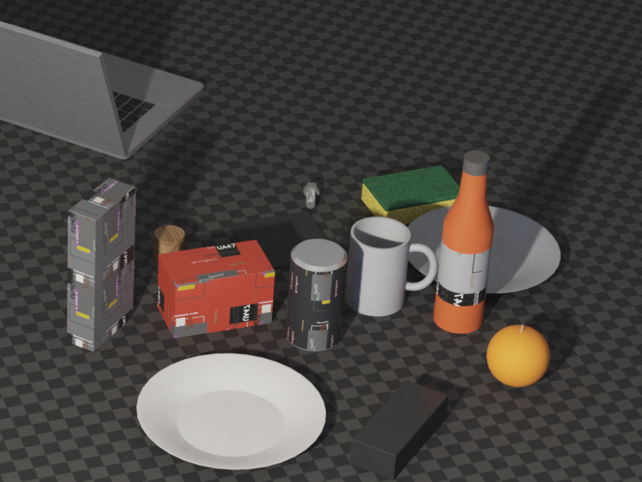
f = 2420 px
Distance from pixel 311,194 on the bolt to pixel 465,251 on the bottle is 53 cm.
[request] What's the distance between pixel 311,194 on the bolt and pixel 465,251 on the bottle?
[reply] 53 cm
